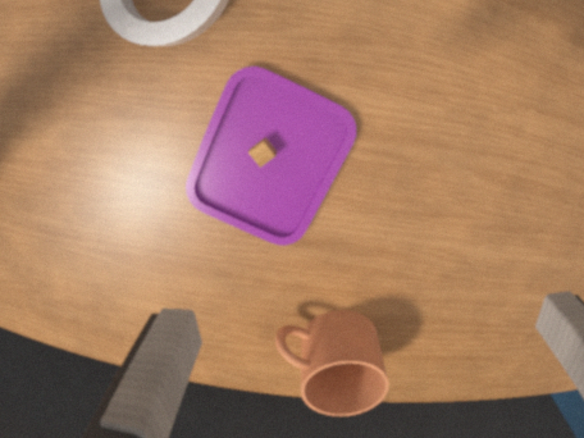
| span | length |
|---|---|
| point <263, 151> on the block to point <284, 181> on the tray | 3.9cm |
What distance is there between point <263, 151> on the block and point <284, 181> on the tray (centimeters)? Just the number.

3.9

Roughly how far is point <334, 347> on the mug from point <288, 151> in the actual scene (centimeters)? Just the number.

18.6

